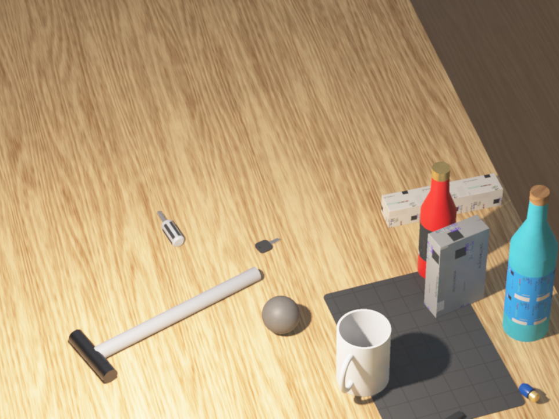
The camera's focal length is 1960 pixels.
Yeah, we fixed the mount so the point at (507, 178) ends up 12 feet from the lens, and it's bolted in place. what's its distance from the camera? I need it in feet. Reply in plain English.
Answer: It's 12 feet away.
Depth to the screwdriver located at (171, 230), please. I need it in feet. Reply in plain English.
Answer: The camera is 8.5 feet from the screwdriver located at (171, 230).
